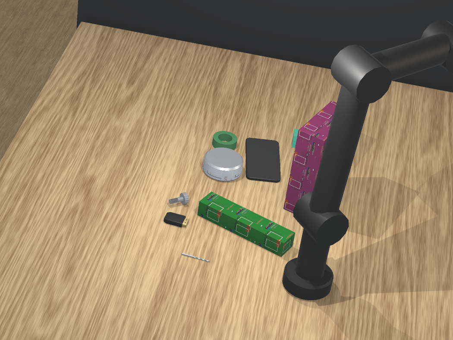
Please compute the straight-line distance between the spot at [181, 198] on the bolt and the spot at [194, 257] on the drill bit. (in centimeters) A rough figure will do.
17 centimetres.
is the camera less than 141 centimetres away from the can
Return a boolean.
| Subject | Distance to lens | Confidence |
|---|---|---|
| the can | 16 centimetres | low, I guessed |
False.
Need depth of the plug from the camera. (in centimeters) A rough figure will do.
242 centimetres.
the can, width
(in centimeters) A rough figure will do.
8 centimetres.
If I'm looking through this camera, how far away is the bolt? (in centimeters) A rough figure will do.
247 centimetres.
